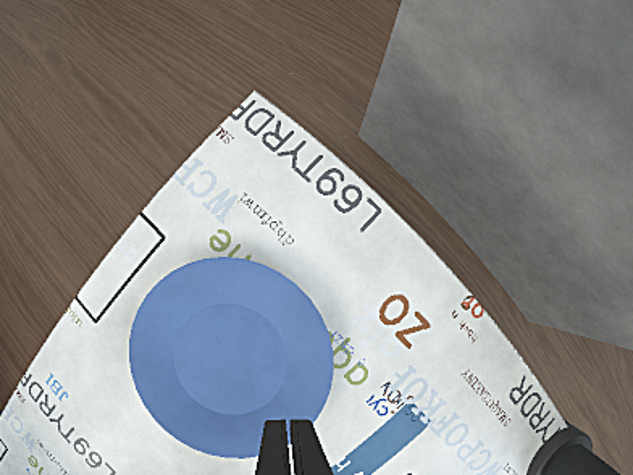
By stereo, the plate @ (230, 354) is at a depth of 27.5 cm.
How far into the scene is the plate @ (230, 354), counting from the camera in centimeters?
The plate @ (230, 354) sits 27.5 cm from the camera.
